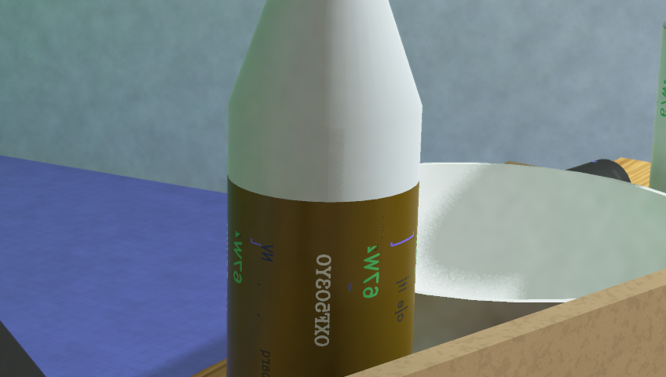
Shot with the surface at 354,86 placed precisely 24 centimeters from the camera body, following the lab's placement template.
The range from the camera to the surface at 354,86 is 24 centimeters.
